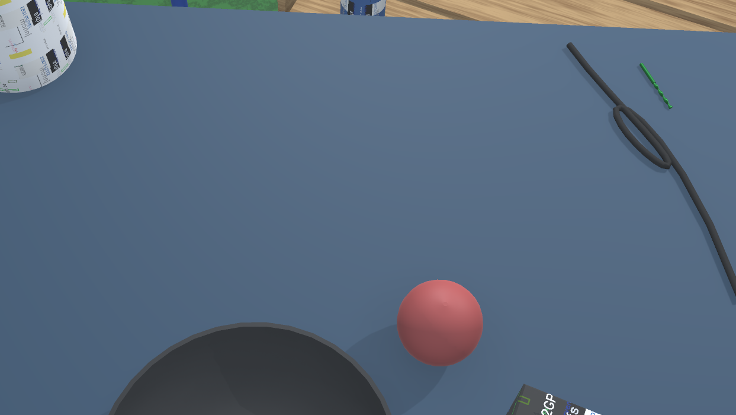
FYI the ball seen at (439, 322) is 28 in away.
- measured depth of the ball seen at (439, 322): 28 in
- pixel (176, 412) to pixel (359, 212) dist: 10.1 in
